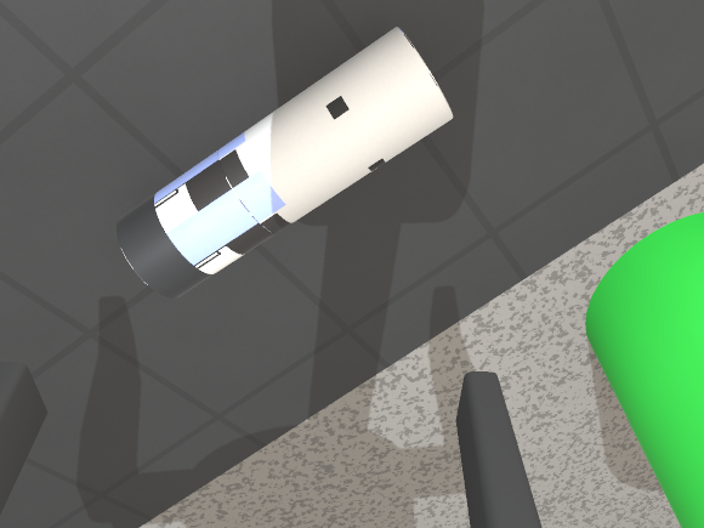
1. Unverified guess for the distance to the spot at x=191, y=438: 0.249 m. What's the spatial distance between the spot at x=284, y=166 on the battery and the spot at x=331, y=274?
0.05 m
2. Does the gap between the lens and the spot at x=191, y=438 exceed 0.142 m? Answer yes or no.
Yes
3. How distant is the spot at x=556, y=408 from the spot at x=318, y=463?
0.085 m
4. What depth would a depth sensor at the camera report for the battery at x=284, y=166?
0.126 m
